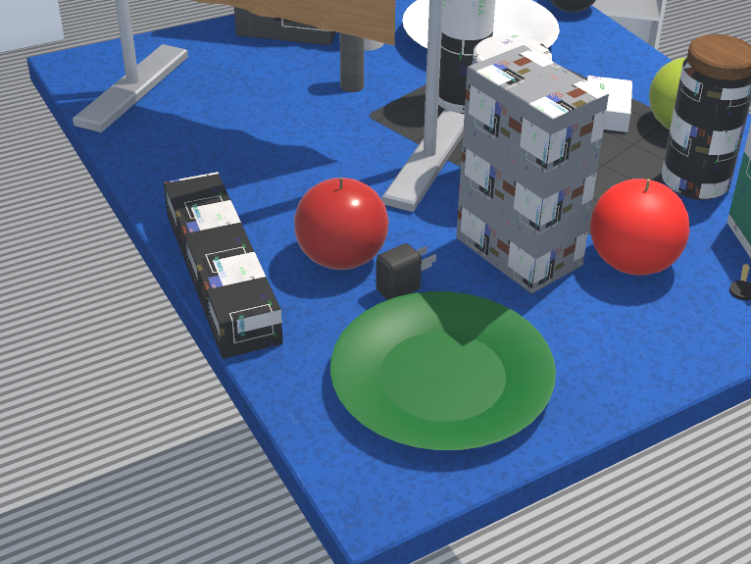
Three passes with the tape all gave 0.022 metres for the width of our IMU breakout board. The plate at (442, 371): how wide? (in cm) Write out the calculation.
Depth: about 84.6 cm
Endpoints: (330, 370), (555, 370)
Size in pixels = 555 - 330 = 225 px
Focal length: about 1150 px
Physical size = depth * size in pixels / focal length = 84.6 * 225 / 1150 = 16.6 cm
